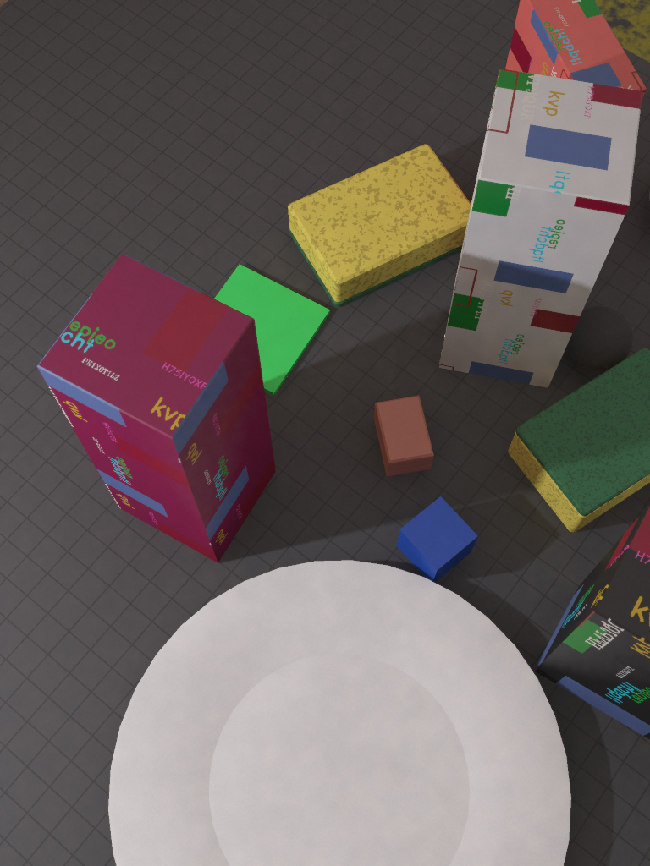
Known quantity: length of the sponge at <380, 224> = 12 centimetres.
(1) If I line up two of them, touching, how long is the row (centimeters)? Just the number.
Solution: 24
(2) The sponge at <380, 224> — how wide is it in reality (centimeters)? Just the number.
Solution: 8
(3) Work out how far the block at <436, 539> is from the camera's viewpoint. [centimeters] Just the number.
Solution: 61.6
